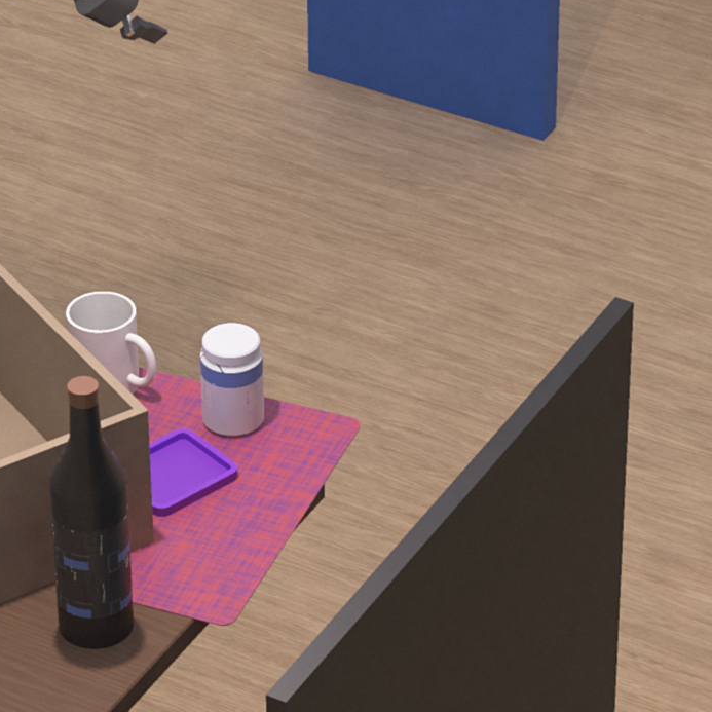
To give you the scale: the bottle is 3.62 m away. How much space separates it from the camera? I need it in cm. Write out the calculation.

Distance from the camera = 362.0 cm (given)
Answer: 362.0 cm
